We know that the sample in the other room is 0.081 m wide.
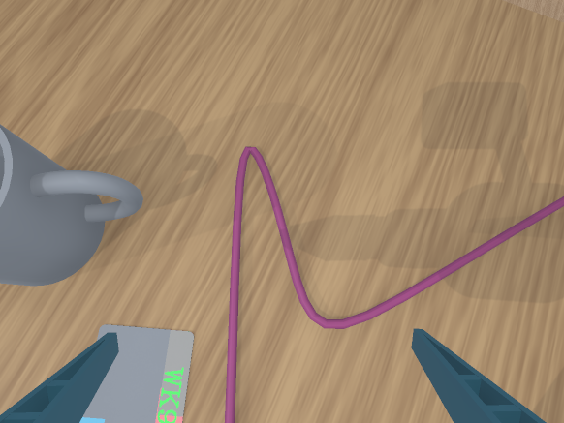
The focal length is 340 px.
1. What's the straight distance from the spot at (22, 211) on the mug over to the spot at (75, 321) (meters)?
0.085 m.
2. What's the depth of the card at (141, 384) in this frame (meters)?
0.184 m.
